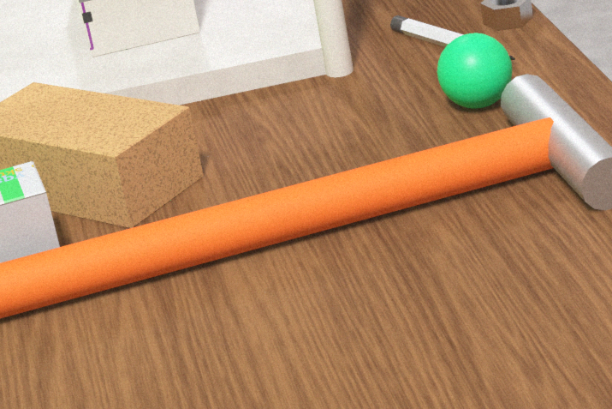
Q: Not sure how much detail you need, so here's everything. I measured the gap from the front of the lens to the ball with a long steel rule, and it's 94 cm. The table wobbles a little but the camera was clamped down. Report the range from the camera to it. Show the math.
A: Depth ≈ 94.0 cm (from the question)
So the depth is 94.0 cm.
